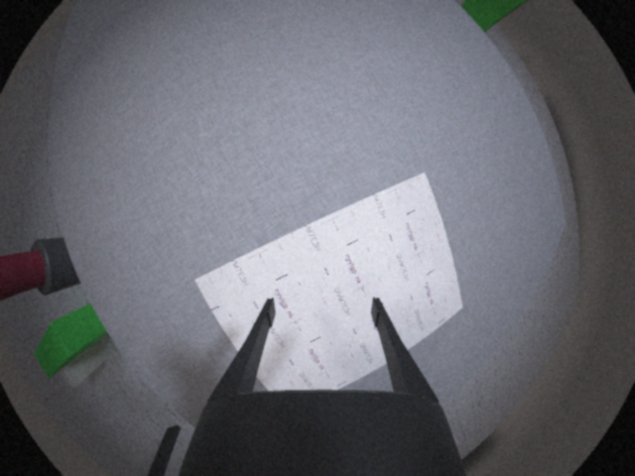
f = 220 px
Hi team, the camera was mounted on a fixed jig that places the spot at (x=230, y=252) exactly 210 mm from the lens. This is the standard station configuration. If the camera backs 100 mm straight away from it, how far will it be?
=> Going by the figure you gave, it's 310 mm.
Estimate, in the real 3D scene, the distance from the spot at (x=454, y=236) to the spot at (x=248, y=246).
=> It comes to 267 mm.
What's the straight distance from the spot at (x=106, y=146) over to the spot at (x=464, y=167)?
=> 508 mm
